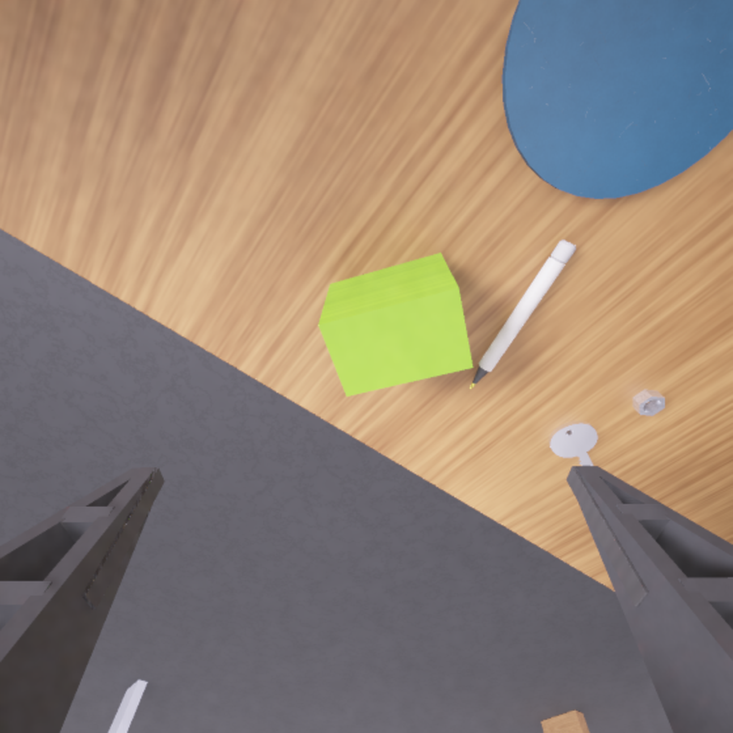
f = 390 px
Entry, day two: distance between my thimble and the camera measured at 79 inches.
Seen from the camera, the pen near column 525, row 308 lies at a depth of 7.2 inches.
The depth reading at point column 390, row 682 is 81.1 inches.
